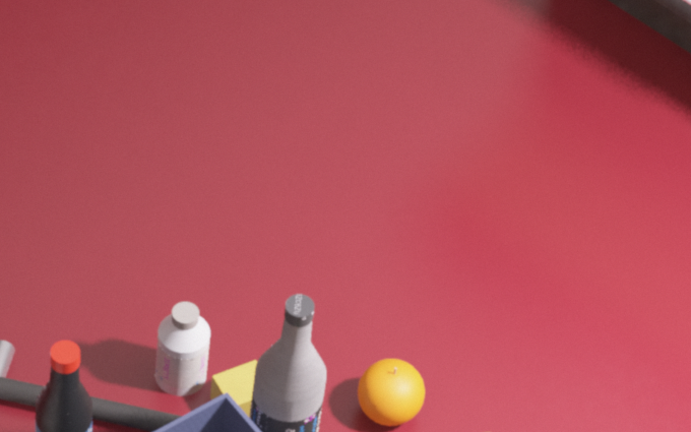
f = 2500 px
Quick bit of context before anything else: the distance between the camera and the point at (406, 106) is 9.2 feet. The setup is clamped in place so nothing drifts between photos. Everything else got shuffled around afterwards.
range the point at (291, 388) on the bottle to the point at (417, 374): 0.7 feet
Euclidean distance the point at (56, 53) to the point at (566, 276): 2.1 feet
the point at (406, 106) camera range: 9.2 feet
